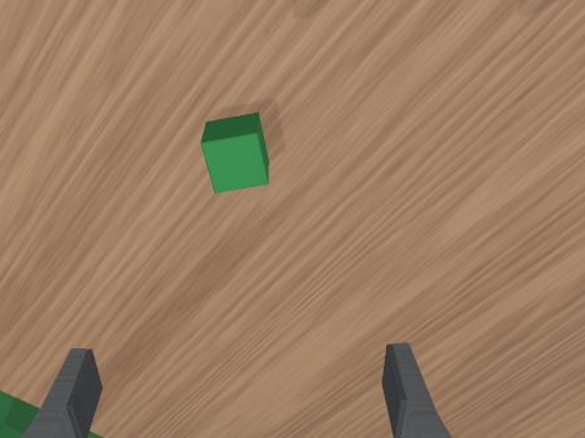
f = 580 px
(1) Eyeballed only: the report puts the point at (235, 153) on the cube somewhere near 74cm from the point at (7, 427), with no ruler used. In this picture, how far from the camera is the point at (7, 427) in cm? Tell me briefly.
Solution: It's 52.6cm away.
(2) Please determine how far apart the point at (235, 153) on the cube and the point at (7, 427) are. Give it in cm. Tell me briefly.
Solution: They're about 40.6cm apart.
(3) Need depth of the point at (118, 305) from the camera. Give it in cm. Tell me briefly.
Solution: I'd estimate 38cm.
